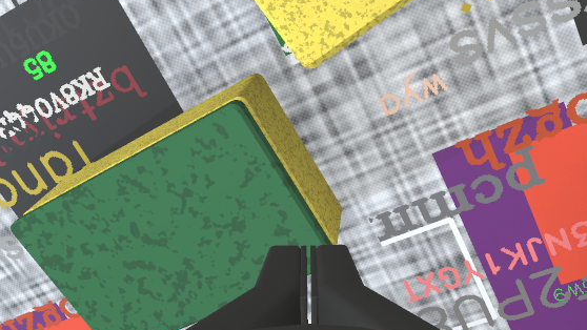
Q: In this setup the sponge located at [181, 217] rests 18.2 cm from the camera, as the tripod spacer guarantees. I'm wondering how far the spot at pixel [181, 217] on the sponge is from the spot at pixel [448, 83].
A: 9.3 cm
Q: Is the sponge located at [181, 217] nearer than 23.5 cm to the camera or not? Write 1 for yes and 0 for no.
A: 1
